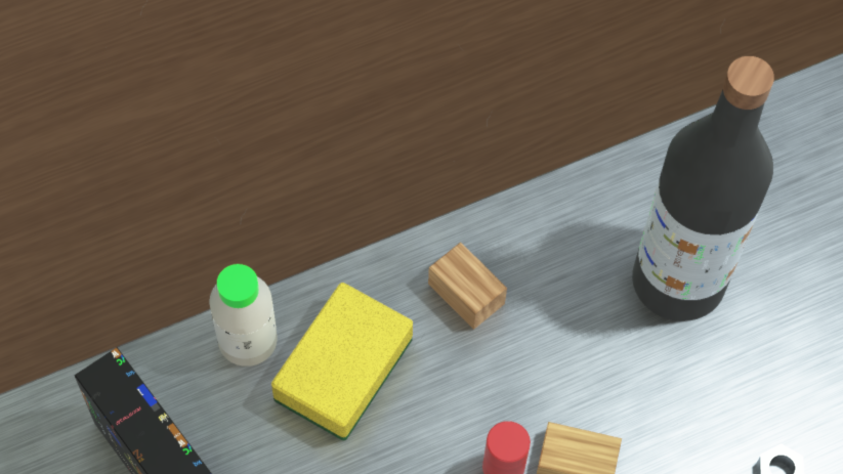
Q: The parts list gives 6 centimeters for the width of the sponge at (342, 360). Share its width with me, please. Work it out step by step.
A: True span = 6.0 cm, as given
So the width is 6.0 cm.
